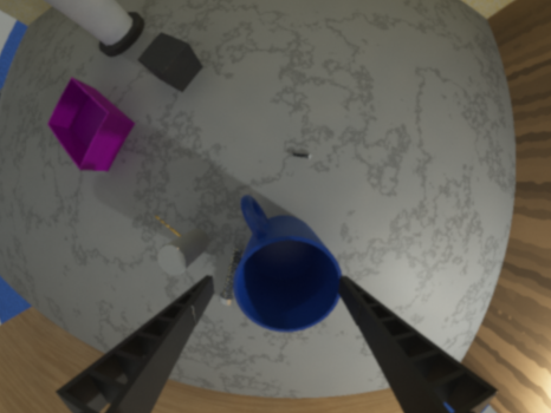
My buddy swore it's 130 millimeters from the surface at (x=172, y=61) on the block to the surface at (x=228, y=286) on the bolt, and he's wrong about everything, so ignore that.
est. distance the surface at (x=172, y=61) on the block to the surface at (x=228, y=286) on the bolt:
272 millimeters.
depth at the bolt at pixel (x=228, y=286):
255 millimeters.
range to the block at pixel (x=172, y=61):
183 millimeters.
